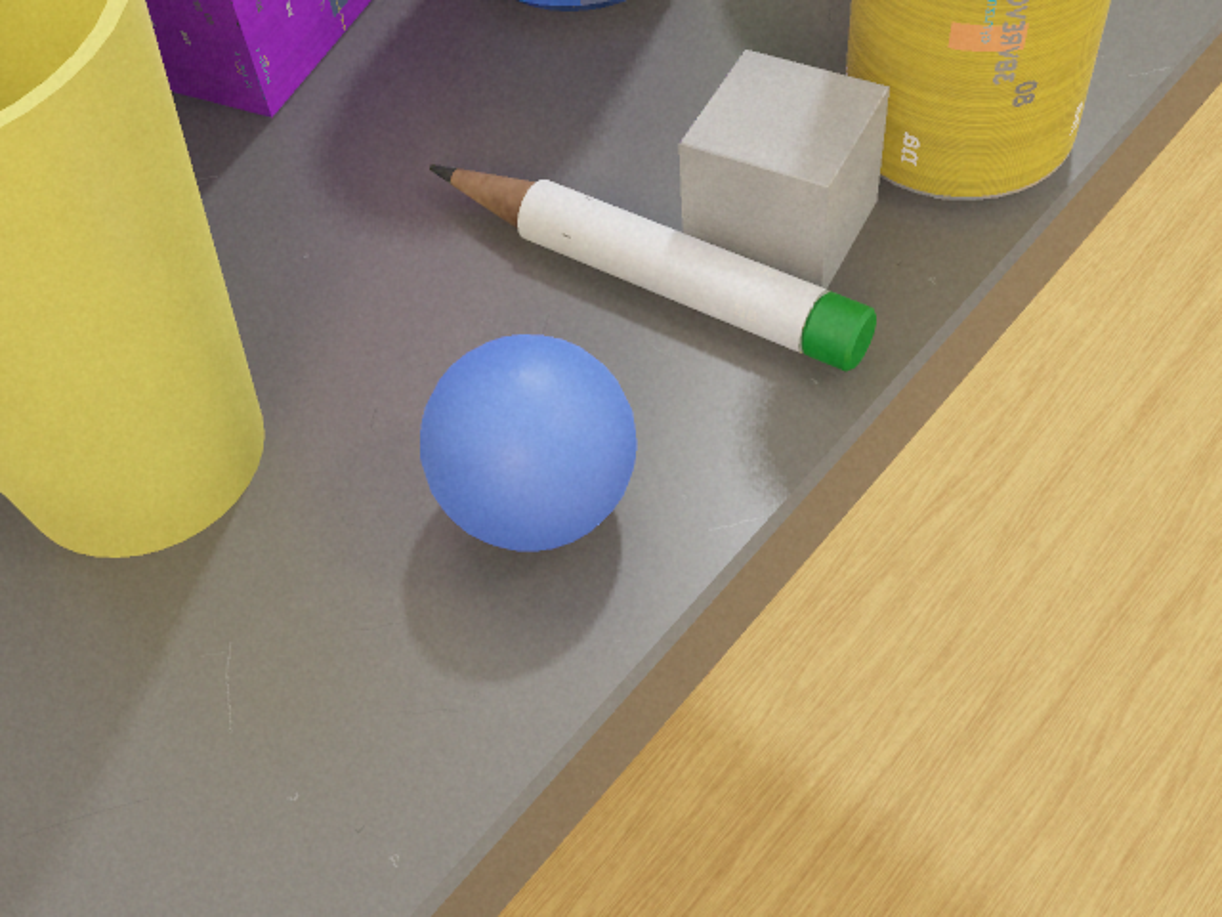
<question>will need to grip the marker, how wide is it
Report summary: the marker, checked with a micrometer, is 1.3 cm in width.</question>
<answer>1.3 cm</answer>
